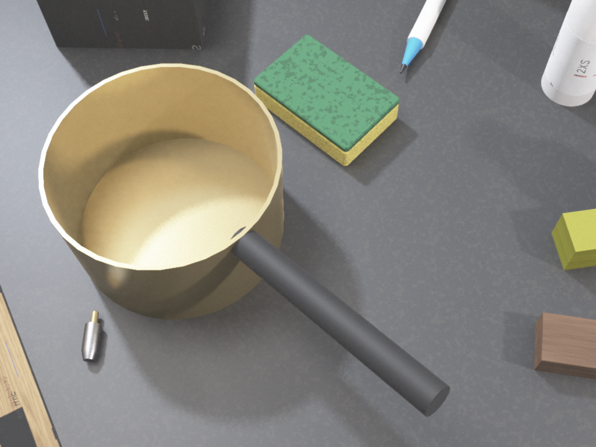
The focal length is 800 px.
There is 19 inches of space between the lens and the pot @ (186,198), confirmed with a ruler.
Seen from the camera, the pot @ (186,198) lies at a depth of 19 inches.
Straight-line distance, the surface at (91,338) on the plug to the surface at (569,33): 13 inches.
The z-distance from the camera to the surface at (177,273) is 15 inches.
